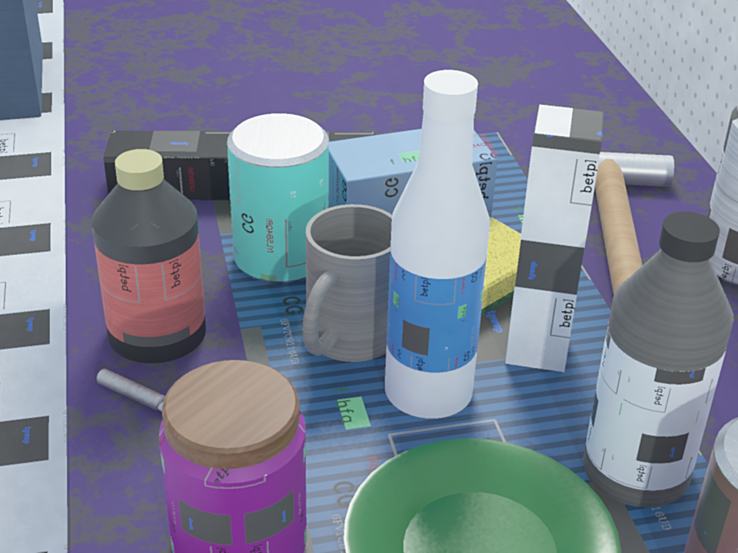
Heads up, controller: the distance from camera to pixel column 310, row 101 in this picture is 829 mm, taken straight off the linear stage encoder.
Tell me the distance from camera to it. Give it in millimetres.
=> 829 mm, going by the figure you gave.
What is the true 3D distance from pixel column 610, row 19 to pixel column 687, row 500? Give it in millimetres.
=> I get 841 mm.
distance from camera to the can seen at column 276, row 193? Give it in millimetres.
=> It's 614 mm away.
